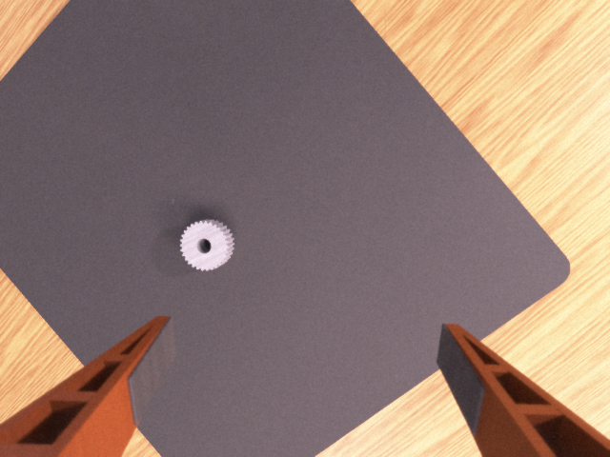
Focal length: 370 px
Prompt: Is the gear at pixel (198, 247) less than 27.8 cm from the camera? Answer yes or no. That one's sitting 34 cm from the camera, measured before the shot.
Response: No

